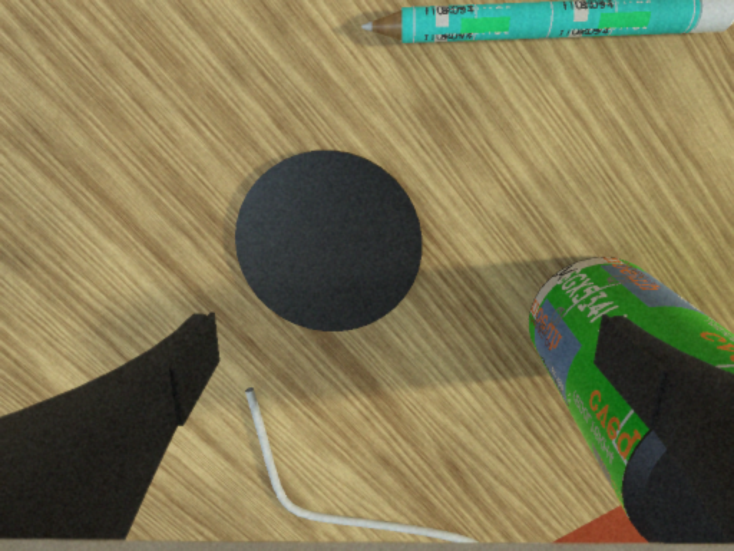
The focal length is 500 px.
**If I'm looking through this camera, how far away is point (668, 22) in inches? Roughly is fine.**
8

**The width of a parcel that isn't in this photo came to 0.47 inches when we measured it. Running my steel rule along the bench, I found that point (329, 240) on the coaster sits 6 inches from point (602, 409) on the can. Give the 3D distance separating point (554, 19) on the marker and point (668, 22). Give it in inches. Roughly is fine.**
2

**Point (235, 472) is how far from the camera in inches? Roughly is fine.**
13

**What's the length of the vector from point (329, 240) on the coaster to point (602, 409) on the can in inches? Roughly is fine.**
6

